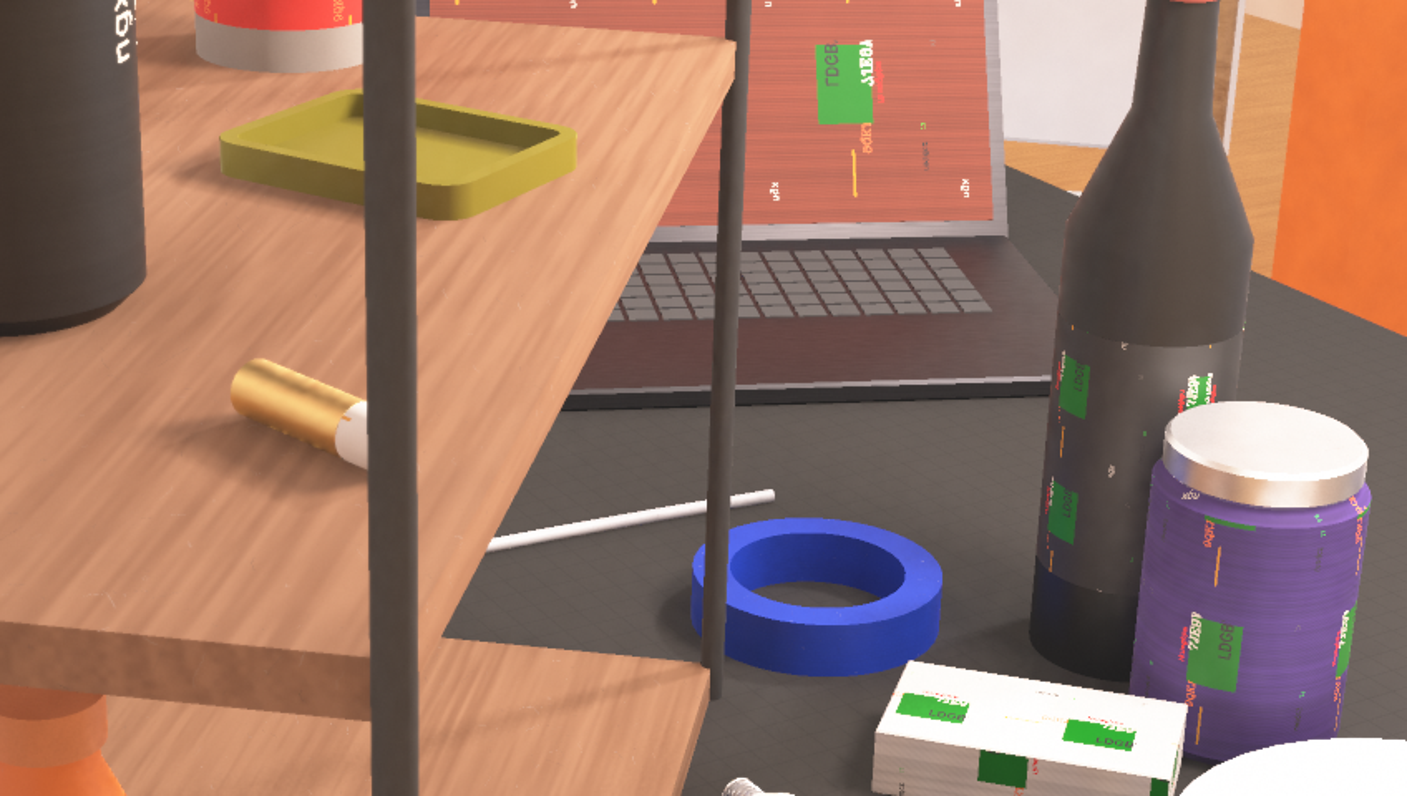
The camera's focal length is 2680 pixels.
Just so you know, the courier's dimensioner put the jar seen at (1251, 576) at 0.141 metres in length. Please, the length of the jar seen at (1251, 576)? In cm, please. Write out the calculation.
True size = 14.1 cm (your figure)
No estimate is needed, so the answer is 14.1 cm.
